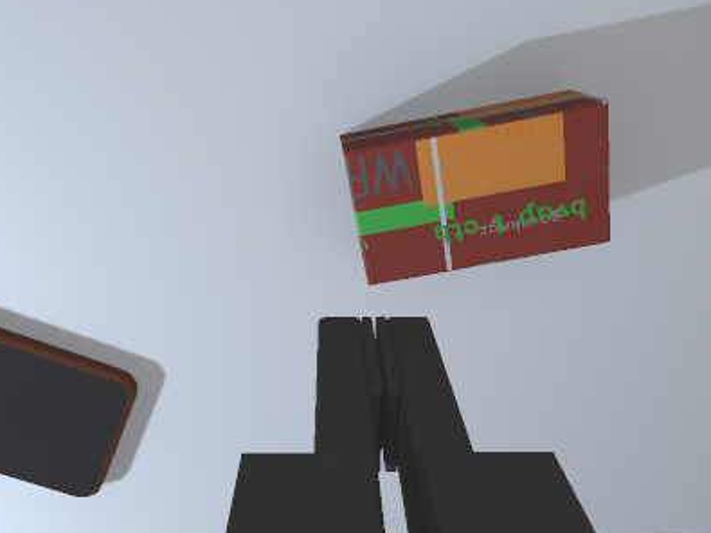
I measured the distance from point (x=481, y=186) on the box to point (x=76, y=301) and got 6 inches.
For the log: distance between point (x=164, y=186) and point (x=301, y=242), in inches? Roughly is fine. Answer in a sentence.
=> A straight line from point (x=164, y=186) to point (x=301, y=242) would be 2 inches long.
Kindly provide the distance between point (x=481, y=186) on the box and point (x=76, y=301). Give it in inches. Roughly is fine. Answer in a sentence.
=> A string stretched from point (x=481, y=186) on the box to point (x=76, y=301) would measure 6 inches.
